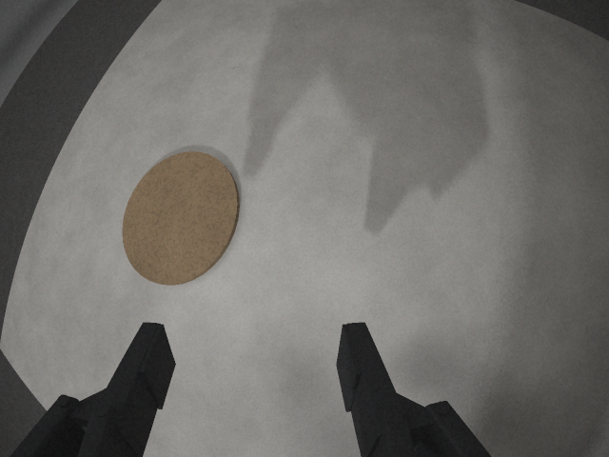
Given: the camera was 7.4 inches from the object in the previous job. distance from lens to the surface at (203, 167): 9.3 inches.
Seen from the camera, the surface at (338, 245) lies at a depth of 7.9 inches.
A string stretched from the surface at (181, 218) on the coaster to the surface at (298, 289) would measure 4.3 inches.
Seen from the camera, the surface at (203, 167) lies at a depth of 9.3 inches.
